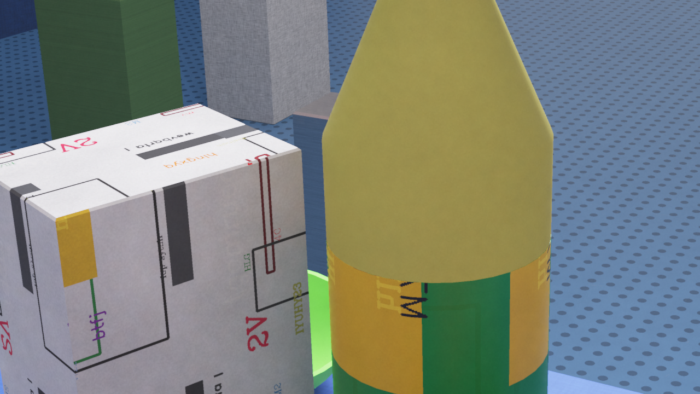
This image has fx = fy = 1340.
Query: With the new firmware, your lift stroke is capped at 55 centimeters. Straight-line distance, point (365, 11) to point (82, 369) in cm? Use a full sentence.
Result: A straight line from point (365, 11) to point (82, 369) would be 406 centimeters long.
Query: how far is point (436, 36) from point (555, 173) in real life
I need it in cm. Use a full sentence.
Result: The direct distance between point (555, 173) and point (436, 36) works out to 266 centimeters.
